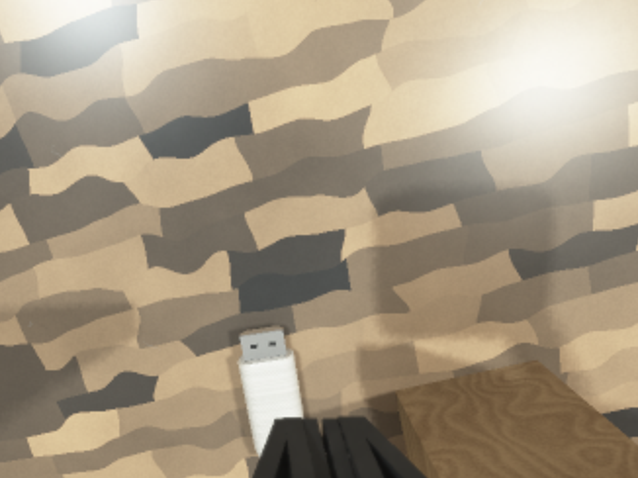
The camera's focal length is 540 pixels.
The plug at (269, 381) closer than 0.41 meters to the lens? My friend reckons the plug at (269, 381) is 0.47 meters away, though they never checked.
Yes.
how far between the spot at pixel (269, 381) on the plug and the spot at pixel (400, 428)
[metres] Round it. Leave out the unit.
0.05
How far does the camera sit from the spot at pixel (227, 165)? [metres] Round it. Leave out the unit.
0.17
